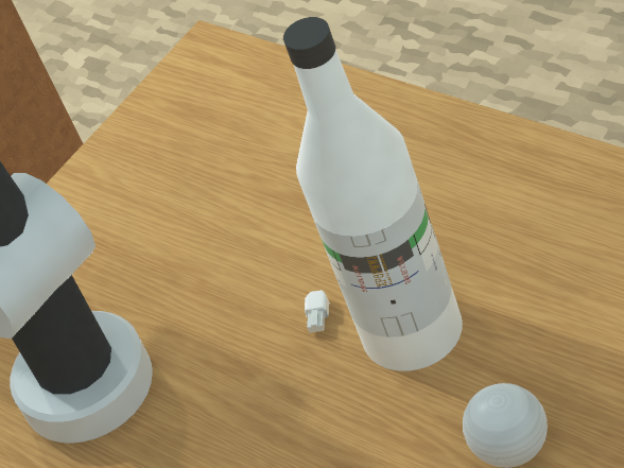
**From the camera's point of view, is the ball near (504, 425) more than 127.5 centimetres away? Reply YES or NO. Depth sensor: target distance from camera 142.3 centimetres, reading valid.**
YES.

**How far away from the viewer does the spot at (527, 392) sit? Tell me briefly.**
144.8 centimetres.

